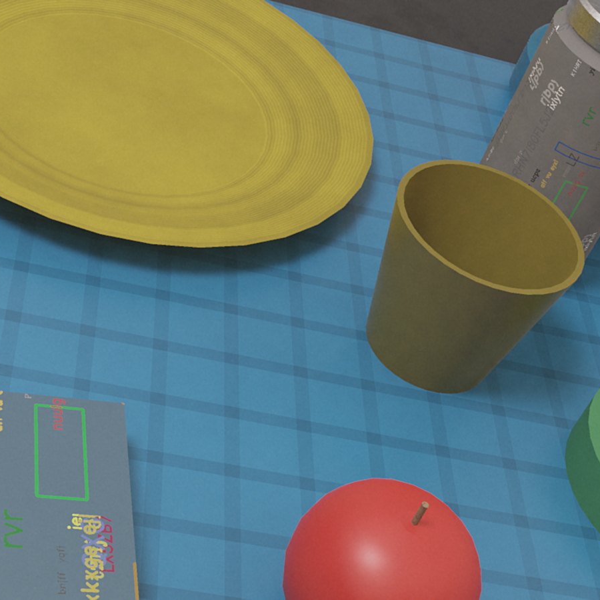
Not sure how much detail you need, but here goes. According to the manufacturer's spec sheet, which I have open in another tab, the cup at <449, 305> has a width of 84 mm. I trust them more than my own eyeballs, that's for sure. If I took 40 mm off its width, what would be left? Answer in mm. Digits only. 44
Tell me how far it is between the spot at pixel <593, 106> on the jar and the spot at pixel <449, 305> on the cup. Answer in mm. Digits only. 134
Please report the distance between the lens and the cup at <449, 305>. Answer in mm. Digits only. 609
